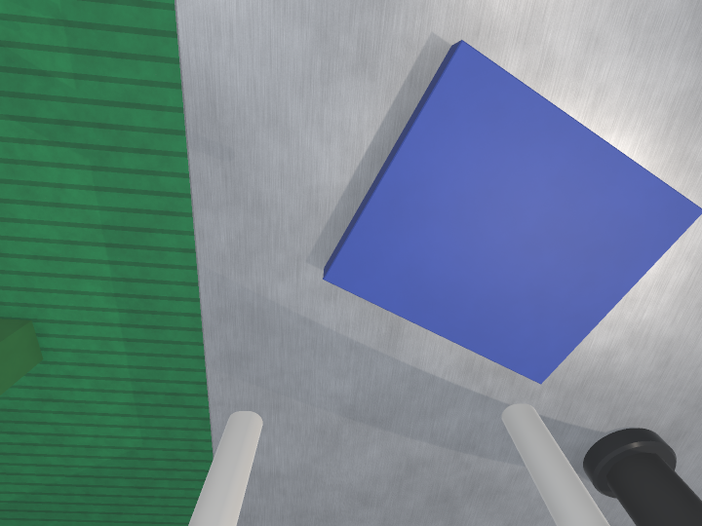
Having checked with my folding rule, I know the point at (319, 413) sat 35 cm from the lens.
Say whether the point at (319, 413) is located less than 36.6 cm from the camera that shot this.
Yep

